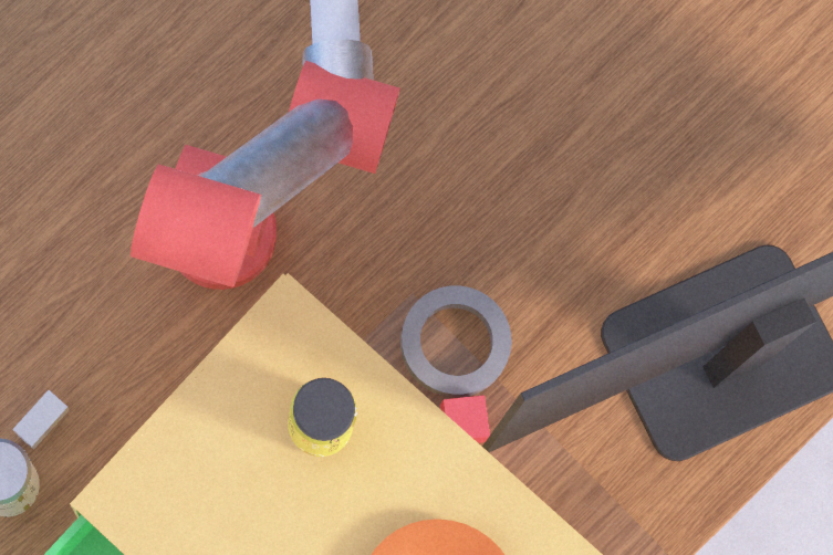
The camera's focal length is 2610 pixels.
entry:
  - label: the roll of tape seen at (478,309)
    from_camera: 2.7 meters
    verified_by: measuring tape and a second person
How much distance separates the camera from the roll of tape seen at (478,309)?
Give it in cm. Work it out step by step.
Distance from the camera ≈ 270.0 cm (given)
So the depth is 270.0 cm.
